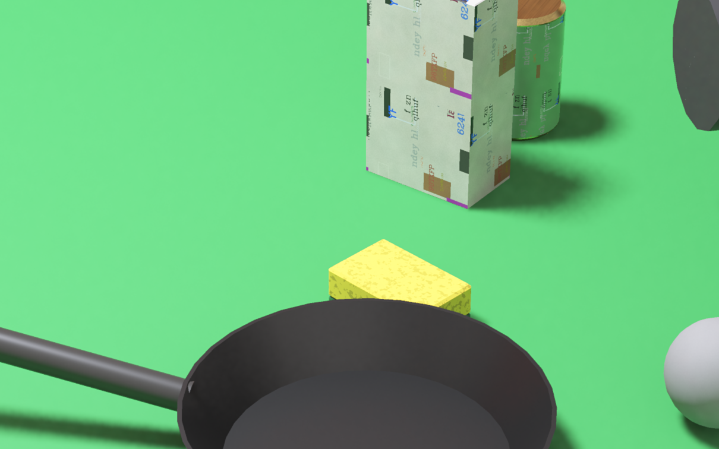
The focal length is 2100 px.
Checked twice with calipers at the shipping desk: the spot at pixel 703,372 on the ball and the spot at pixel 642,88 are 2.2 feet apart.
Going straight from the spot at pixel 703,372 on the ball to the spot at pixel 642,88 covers 2.2 feet.
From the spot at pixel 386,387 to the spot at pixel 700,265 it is 1.3 feet.
